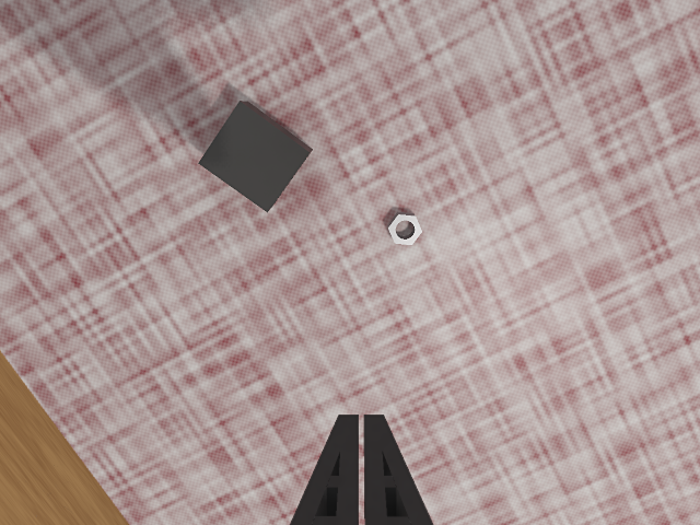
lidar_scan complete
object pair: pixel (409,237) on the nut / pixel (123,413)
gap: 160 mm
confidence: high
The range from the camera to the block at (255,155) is 230 mm.
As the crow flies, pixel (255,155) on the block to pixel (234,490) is 167 mm.
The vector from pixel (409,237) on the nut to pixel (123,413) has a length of 160 mm.
